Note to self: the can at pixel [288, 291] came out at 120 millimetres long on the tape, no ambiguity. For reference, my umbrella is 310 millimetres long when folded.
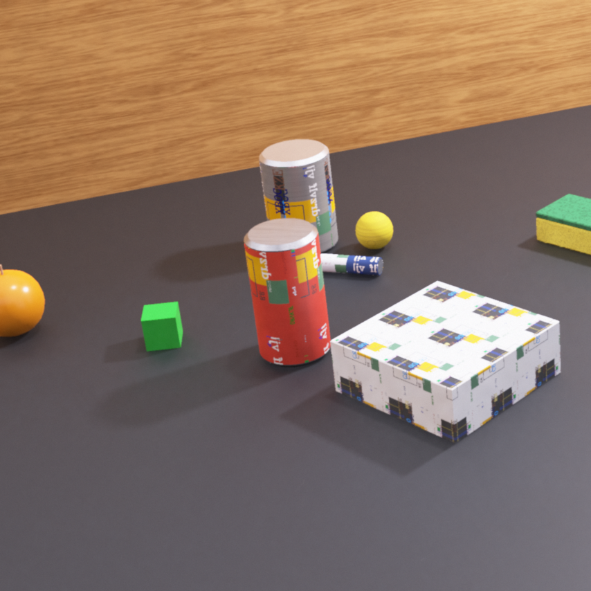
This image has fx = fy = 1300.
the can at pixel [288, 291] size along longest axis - 120 millimetres
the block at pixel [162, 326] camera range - 1101 millimetres
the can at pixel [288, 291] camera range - 1025 millimetres
